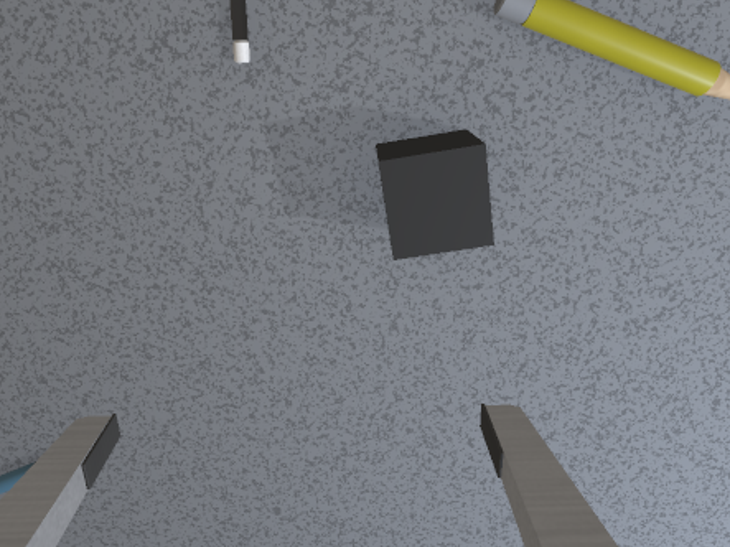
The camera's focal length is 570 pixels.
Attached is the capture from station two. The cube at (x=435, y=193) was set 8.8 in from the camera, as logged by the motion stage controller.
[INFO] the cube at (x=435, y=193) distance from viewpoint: 8.8 in
